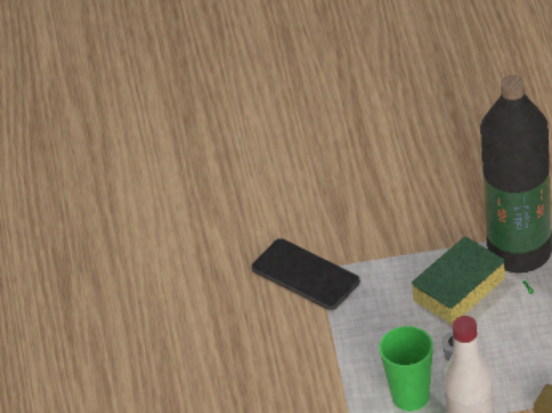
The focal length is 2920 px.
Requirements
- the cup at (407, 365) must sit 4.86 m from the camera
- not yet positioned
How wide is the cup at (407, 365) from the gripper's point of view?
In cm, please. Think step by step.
Distance from the camera ≈ 370.6 cm
Edge pixels: (385, 368), (431, 368)
Span in the image = 431 − 385 = 46 px
Real span = distance from the camera × span in the image ÷ focal length = 370.6 × 46 ÷ 2920 = 5.8 cm
